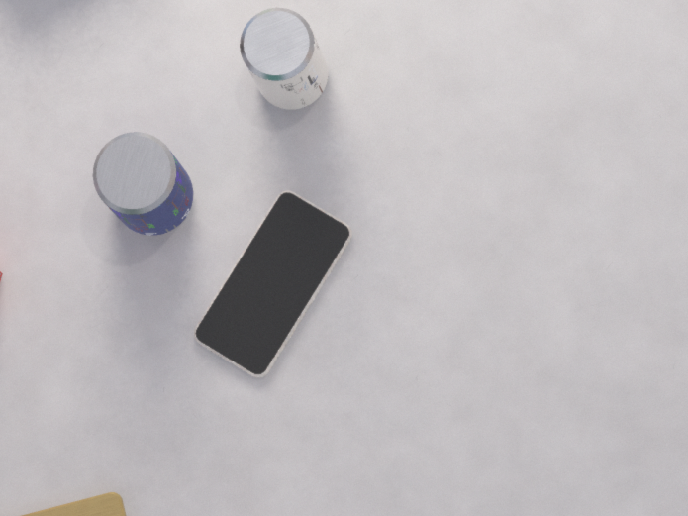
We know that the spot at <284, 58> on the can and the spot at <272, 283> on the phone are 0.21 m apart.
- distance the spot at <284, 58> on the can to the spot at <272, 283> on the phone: 0.21 m
